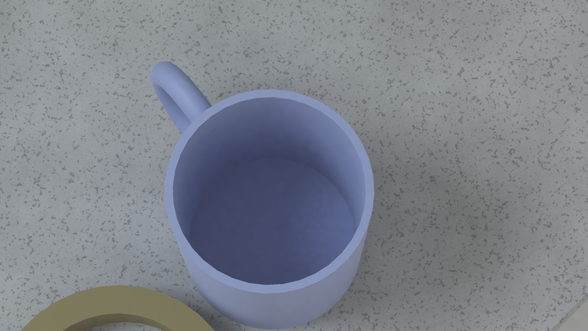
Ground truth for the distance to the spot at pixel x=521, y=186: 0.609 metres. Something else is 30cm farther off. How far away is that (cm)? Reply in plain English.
It works out to 90.9cm.
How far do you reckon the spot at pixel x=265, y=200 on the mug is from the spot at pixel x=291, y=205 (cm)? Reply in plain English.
The straight-line distance between the spot at pixel x=265, y=200 on the mug and the spot at pixel x=291, y=205 is 1.1cm.
